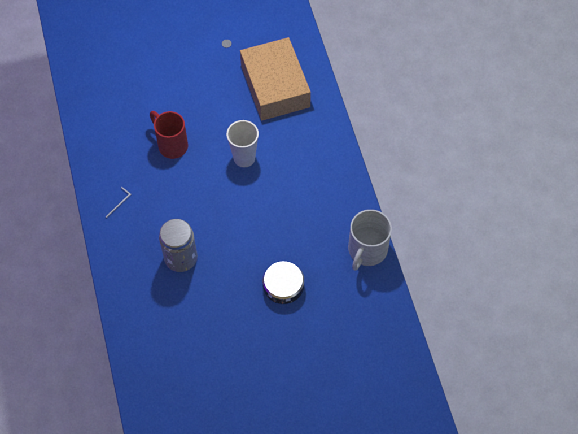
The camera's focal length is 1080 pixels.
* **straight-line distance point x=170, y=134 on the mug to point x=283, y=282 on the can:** 0.45 meters.
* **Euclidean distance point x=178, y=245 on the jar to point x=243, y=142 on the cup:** 0.33 meters.
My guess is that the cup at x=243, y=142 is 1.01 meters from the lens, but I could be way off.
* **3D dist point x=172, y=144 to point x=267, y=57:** 0.3 meters.
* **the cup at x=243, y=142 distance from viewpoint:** 2.34 meters.
